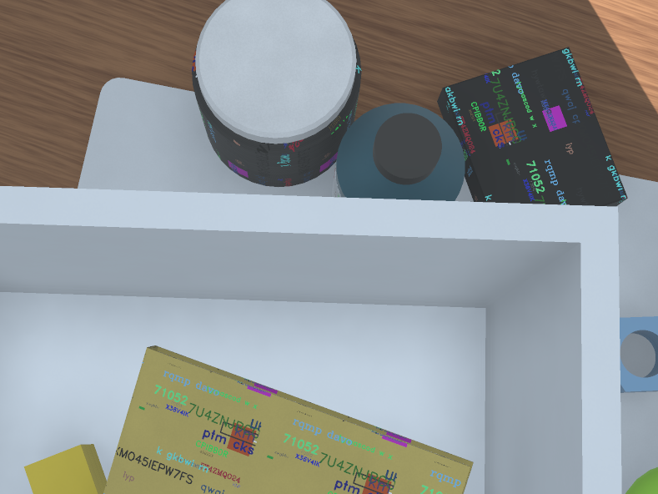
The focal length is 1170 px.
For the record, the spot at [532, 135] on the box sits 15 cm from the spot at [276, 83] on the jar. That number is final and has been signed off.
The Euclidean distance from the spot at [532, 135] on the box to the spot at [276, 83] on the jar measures 15 cm.
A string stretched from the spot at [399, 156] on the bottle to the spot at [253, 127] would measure 7 cm.
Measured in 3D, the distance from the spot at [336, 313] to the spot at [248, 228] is 22 cm.
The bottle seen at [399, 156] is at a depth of 51 cm.
